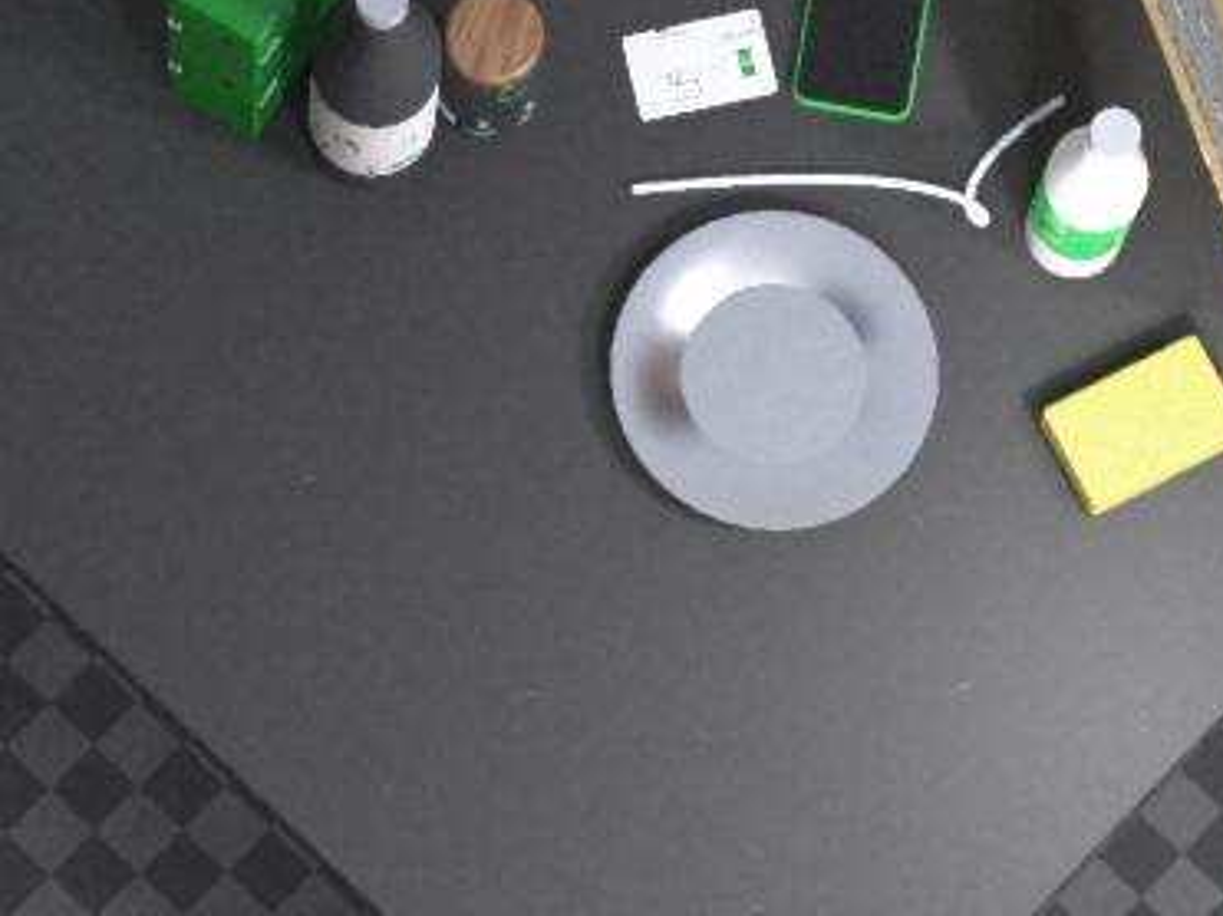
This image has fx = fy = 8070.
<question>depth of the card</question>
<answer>495cm.</answer>
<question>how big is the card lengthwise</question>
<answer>8cm.</answer>
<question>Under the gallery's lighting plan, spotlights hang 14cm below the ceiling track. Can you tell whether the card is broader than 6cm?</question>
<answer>Nope.</answer>
